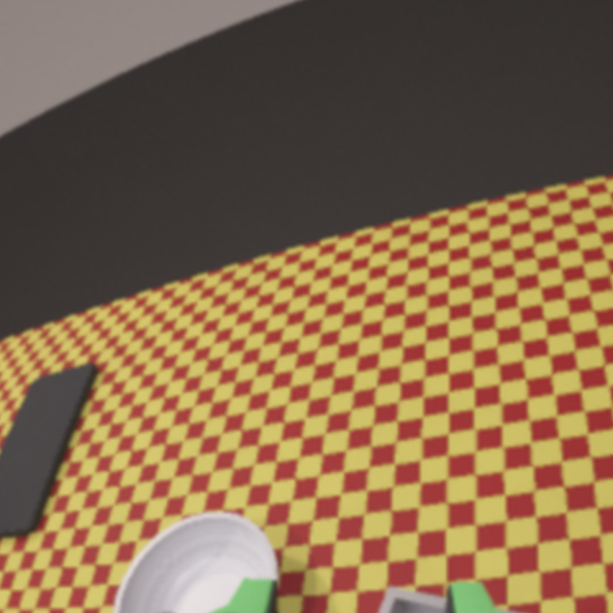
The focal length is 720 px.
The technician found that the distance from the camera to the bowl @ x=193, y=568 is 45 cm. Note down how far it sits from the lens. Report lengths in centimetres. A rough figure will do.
45 cm
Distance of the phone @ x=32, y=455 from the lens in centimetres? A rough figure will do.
approx. 62 cm
